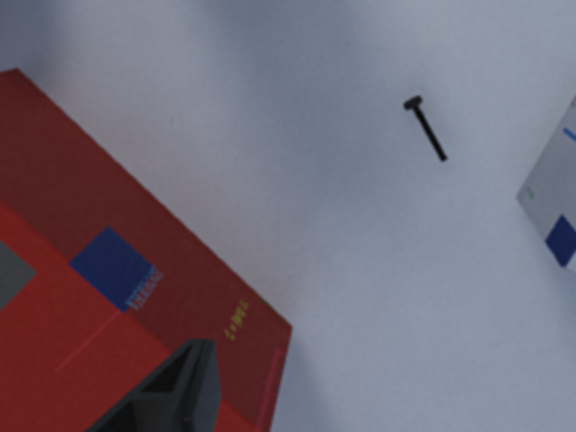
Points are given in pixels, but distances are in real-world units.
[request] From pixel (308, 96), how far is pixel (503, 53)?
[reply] 72mm.
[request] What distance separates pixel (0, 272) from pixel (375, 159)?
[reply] 131mm.
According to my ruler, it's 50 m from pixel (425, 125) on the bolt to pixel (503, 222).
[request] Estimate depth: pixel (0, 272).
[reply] 209mm.
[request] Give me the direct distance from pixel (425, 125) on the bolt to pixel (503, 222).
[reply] That 50 m doesn't fit this picture. I'd estimate 50mm.
